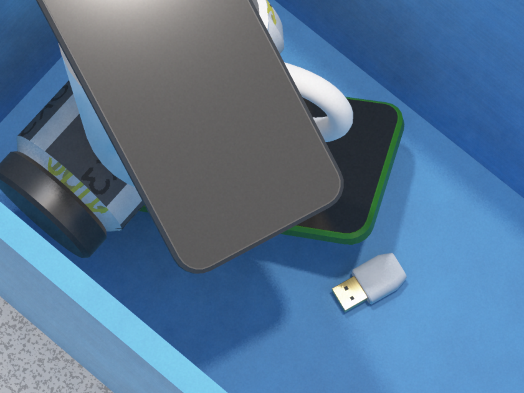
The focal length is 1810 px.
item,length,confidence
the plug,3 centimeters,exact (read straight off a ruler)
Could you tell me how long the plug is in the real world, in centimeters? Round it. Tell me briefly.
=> It's 3 centimeters, as stated.
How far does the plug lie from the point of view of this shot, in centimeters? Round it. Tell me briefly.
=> That's 76 centimeters.
